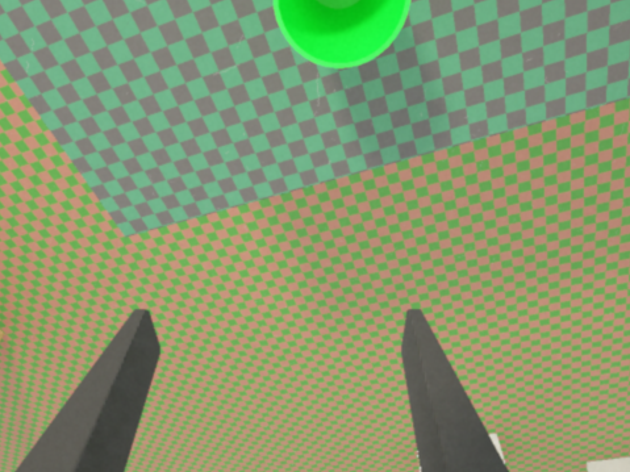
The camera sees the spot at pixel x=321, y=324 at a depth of 1695 millimetres.
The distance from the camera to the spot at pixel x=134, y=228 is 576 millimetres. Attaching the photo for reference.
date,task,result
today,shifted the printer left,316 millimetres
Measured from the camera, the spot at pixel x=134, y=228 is 576 millimetres away.
